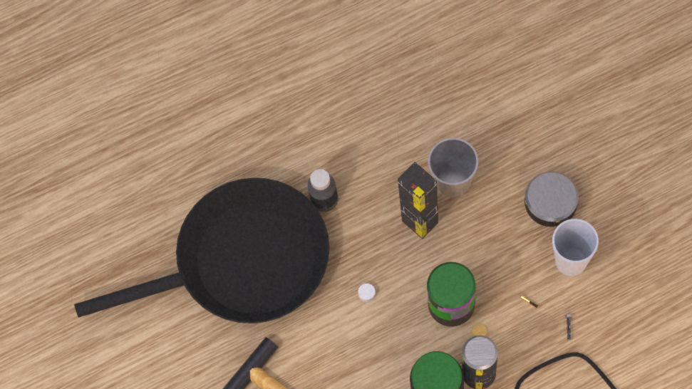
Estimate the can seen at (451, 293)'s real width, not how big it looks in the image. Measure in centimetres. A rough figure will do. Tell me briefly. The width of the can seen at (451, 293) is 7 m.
Roughly 7 cm. The 7 m figure must have the wrong number or unit.

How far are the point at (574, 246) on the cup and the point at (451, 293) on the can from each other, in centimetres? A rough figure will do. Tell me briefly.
That's roughly 24 cm.

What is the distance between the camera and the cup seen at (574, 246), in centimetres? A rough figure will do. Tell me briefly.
I'd say 265 cm.

